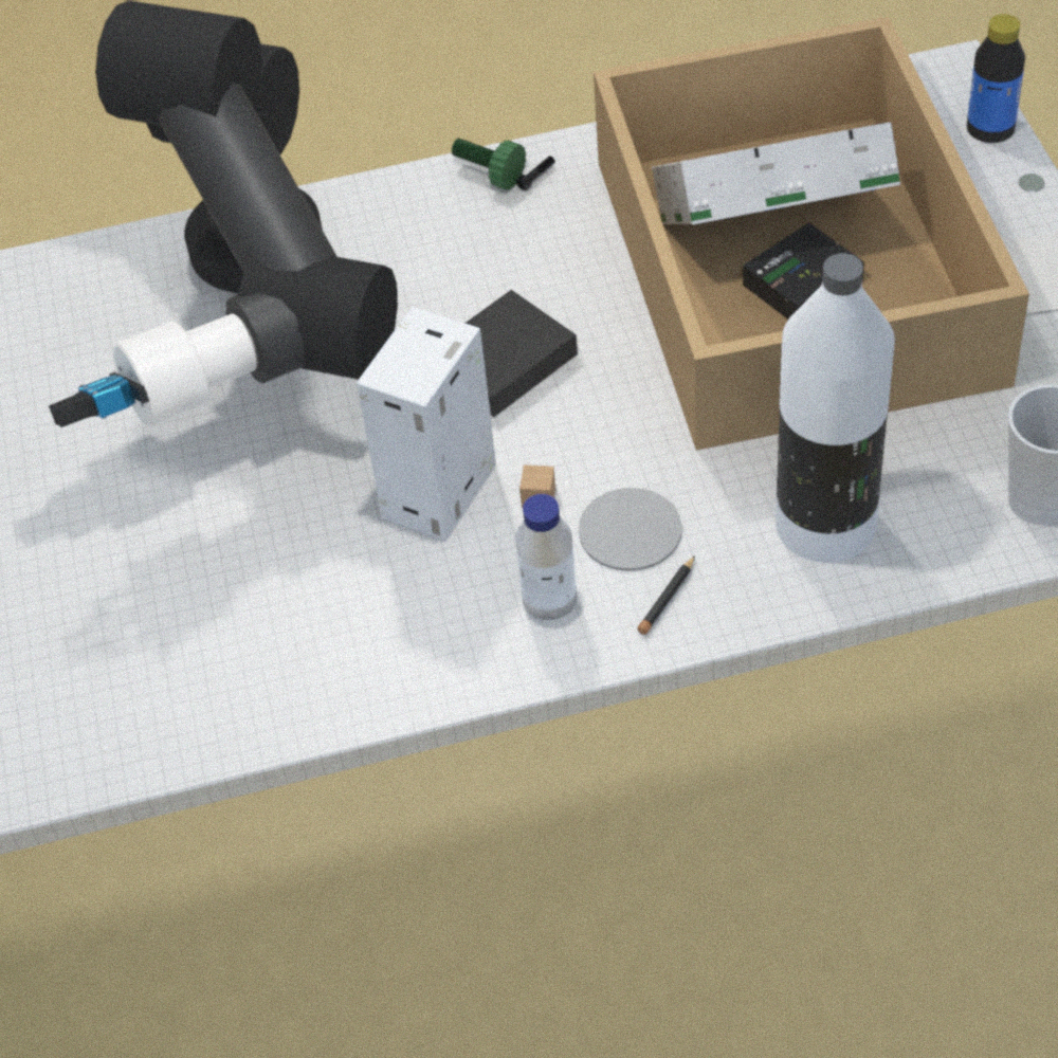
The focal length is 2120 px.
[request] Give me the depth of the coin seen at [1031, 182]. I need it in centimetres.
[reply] 211
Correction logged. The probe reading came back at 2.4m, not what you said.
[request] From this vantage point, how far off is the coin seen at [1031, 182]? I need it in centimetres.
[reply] 240
